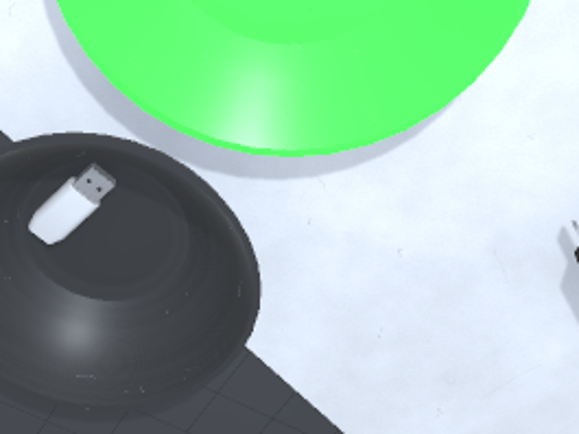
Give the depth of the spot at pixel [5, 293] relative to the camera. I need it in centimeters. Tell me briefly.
Approximately 40.3 centimetres.
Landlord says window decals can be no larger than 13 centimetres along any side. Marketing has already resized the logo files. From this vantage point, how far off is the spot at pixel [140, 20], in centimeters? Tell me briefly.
Depth: 34 centimetres.
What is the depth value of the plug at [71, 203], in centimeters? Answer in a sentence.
It's about 38.1 centimetres away.
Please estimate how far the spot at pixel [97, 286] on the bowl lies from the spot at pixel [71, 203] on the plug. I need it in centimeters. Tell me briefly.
Looks like 5 centimetres.
